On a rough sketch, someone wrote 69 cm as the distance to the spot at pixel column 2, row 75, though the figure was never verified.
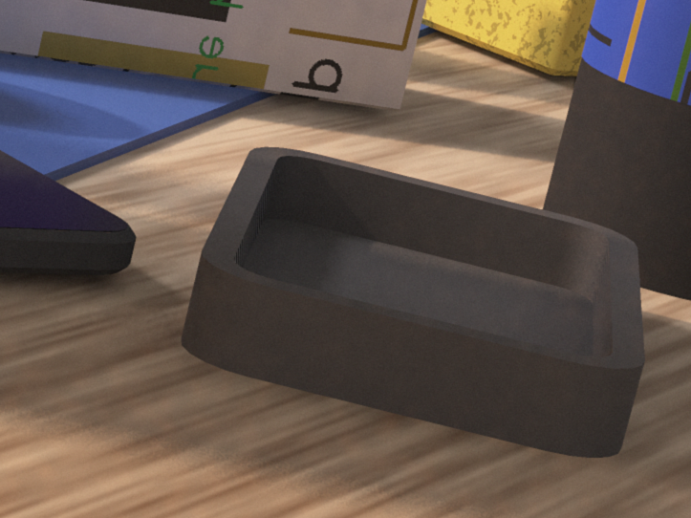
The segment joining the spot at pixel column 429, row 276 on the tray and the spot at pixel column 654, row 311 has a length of 5.6 cm.
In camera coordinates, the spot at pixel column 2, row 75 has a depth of 77.6 cm.
